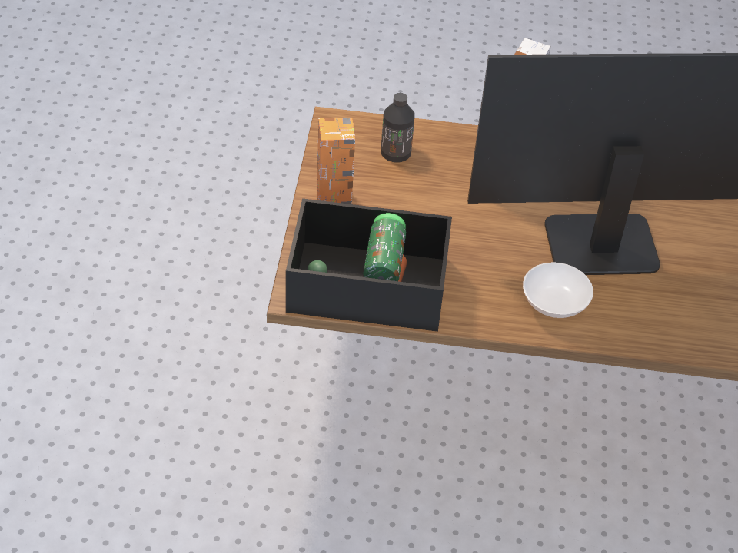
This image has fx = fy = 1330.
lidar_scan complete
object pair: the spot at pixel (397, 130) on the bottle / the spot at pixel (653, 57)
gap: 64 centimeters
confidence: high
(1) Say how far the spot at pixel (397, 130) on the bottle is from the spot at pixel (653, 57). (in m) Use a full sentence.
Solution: The segment joining the spot at pixel (397, 130) on the bottle and the spot at pixel (653, 57) has a length of 0.64 meters.
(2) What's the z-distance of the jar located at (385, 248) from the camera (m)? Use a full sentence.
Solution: Measured from the camera, the jar located at (385, 248) is 2.56 meters away.
